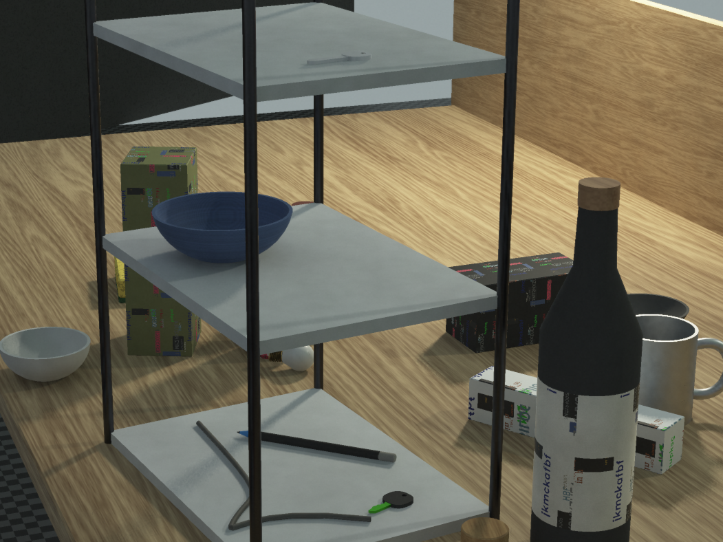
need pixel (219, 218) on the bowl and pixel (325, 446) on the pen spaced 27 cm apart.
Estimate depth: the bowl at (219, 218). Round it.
Looks like 140 cm.

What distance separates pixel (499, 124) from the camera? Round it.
Its depth is about 264 cm.

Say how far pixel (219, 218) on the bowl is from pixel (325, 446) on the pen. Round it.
Around 22 cm, point to point.

